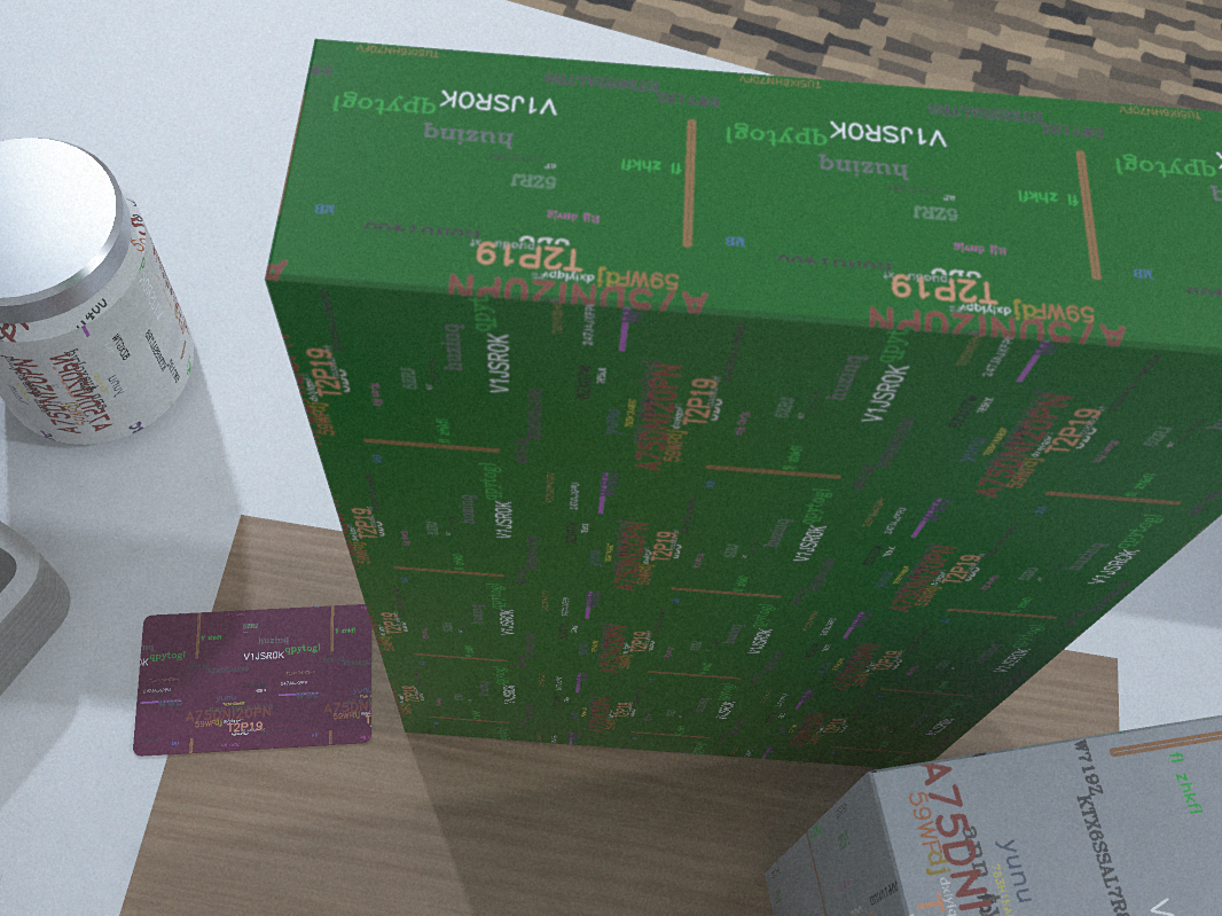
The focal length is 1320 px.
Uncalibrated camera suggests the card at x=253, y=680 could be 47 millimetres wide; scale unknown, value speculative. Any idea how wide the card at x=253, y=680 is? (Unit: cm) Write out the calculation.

Distance from the camera ≈ 49.2 cm
Opposite edges: (248, 610), (255, 749)
Size in the image = √((255 − 248)² + (749 − 610)²) = 139 px
Physical size = distance from the camera × size in the image ÷ focal length = 49.2 × 139 ÷ 1320 = 5.2 cm
